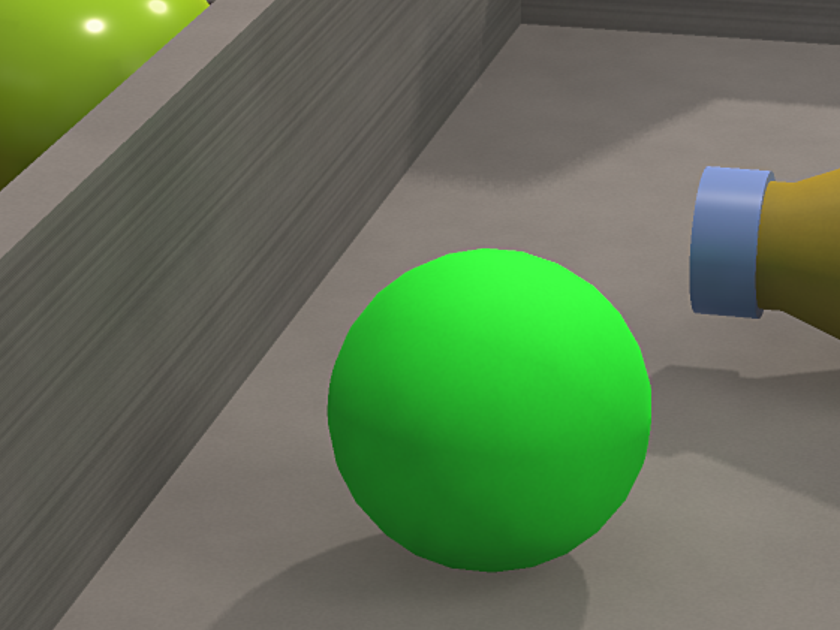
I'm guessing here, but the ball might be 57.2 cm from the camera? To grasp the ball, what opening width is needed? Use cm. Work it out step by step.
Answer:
Depth ≈ 49.8 cm
Endpoints: (328, 410), (650, 410)
Size in pixels = 650 − 328 = 322 px
Focal length ≈ 2900 px
True size = depth × size in pixels ÷ focal length = 49.8 × 322 ÷ 2900 = 5.5 cm
